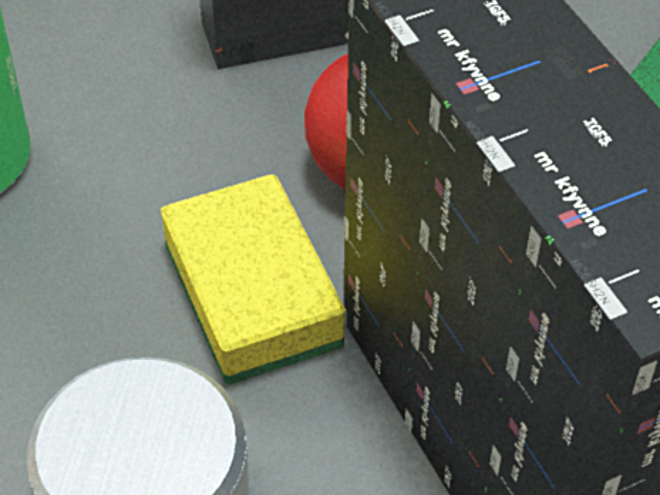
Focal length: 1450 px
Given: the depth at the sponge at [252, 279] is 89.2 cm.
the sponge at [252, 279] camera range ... 89.2 cm
